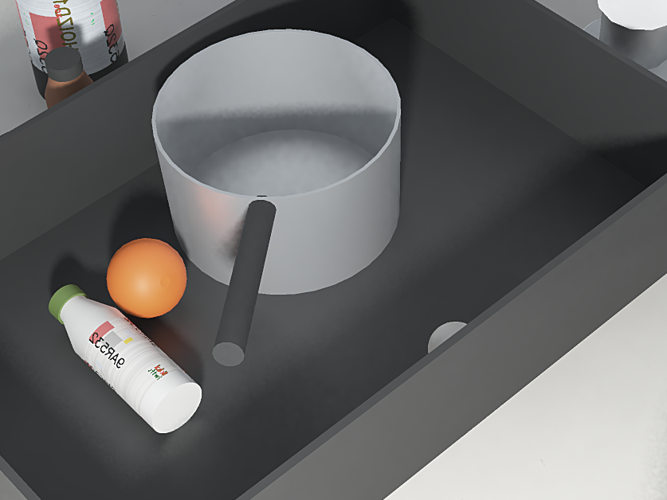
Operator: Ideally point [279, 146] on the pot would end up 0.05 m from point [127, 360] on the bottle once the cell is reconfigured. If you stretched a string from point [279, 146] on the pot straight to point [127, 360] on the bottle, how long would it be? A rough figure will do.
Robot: ~0.29 m
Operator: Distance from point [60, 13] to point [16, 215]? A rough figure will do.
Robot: ~0.19 m
